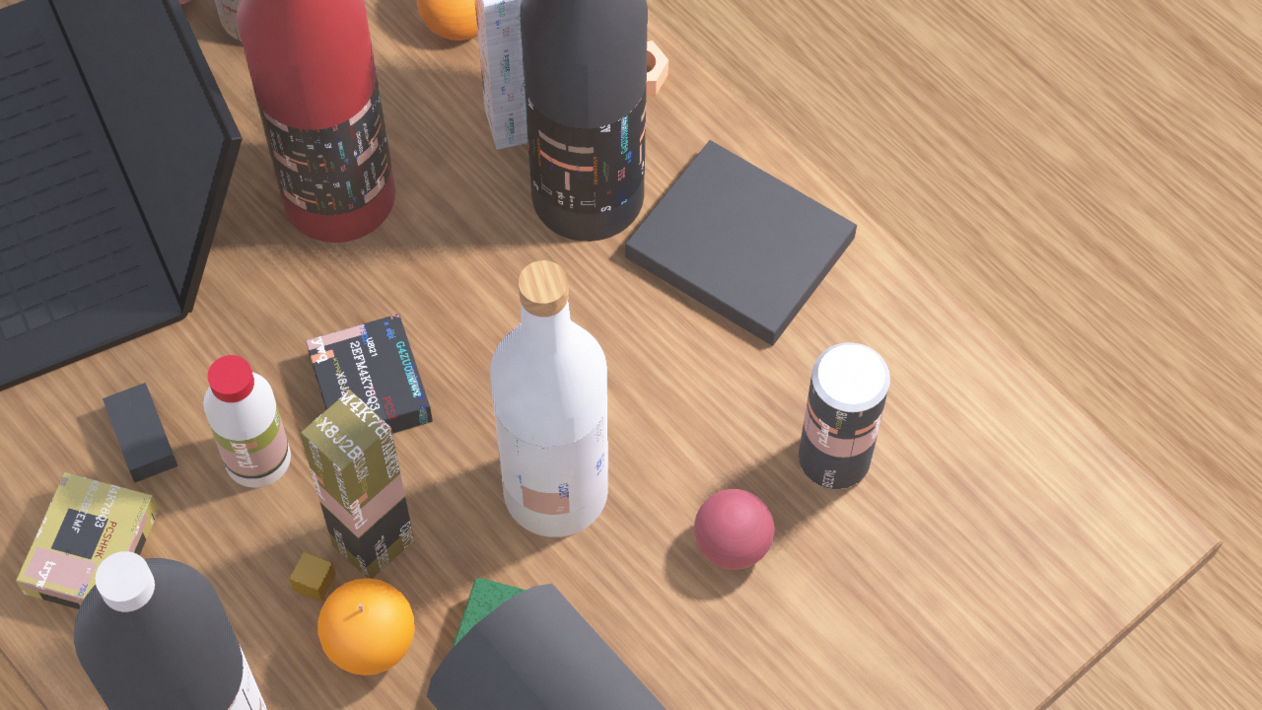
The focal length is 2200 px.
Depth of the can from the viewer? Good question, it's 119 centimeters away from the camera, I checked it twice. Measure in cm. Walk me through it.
Depth = 119.0 cm (from the question)
Answer: 119.0 cm
